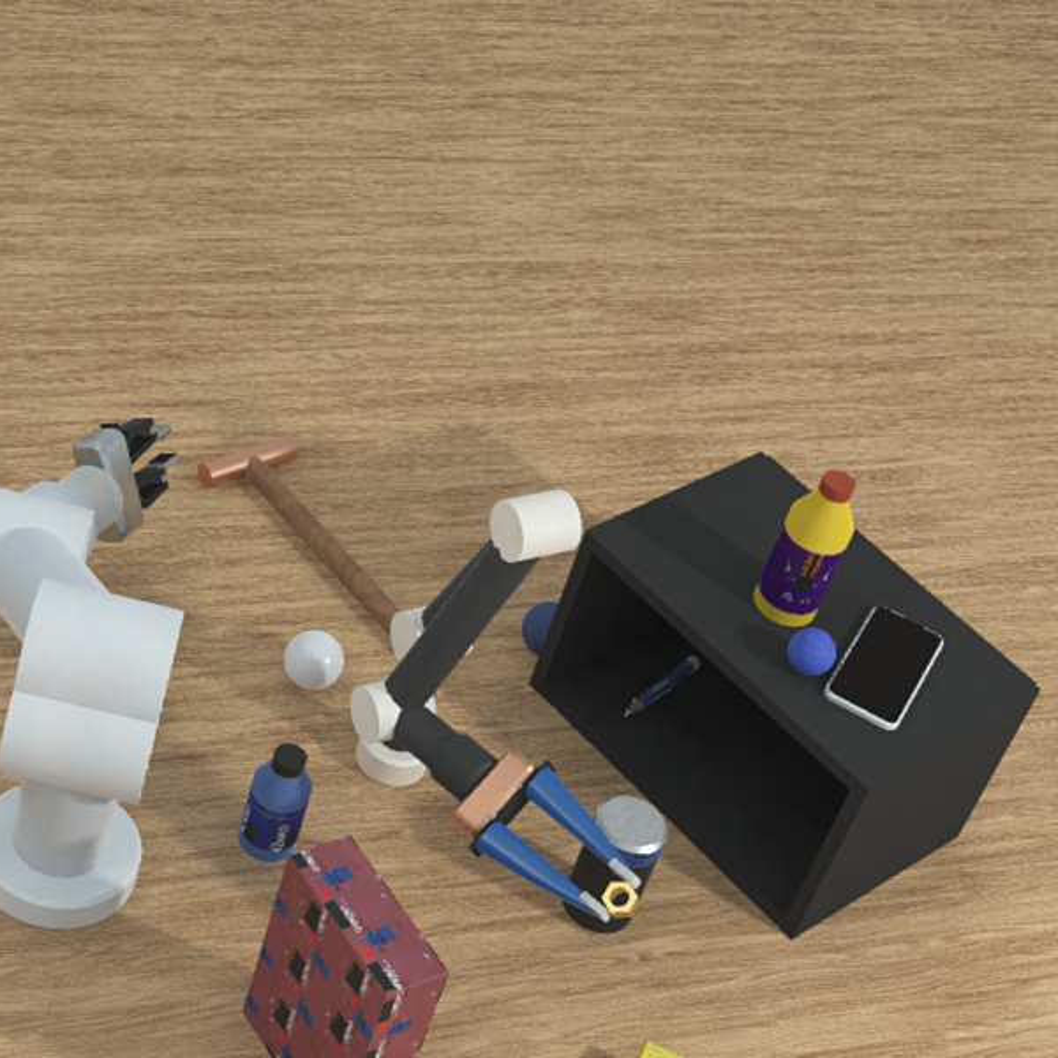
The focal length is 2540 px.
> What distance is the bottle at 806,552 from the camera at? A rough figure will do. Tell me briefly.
227 centimetres or so.
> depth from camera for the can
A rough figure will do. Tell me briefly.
It's roughly 221 centimetres from the lens.
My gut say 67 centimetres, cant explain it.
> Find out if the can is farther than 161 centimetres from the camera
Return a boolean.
true
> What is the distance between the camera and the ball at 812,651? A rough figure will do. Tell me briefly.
Its depth is about 226 centimetres.
